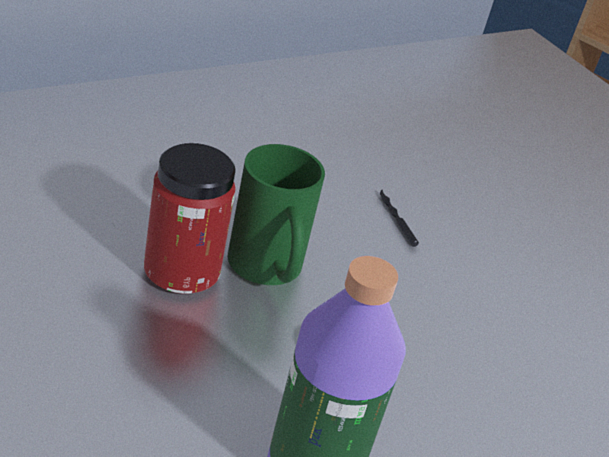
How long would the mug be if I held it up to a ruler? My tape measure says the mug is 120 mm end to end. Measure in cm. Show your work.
Real size = 12.0 cm (your figure)
So the length is 12.0 cm.
